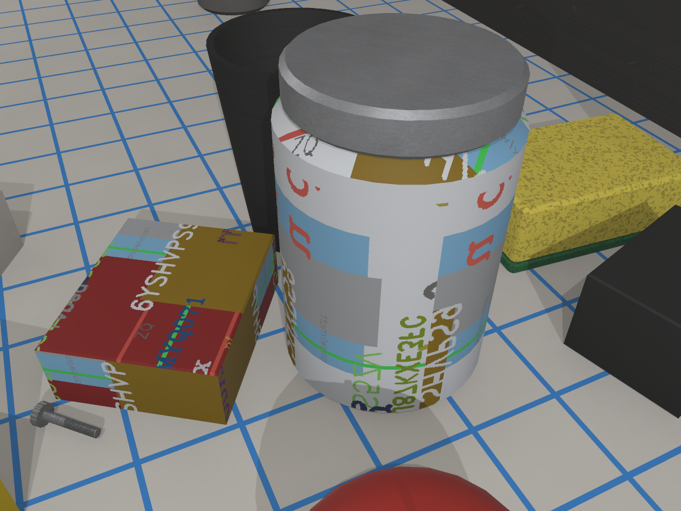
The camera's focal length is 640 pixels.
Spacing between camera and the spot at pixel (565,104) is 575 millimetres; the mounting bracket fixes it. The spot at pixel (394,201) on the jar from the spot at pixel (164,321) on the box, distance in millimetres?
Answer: about 143 millimetres
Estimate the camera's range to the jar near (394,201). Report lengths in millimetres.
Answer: about 228 millimetres
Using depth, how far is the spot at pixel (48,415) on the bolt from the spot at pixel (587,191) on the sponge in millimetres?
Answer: about 319 millimetres
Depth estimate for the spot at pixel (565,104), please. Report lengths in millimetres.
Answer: 575 millimetres
